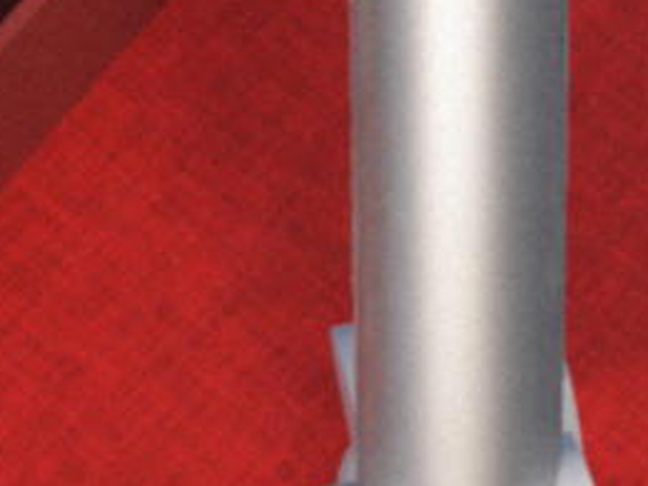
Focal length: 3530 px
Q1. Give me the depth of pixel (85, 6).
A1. 148.5 centimetres

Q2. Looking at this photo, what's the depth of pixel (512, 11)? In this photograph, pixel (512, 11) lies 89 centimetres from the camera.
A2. 89 centimetres

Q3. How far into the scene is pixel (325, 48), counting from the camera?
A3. 156.1 centimetres

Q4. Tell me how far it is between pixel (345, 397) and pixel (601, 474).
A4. 19.8 centimetres

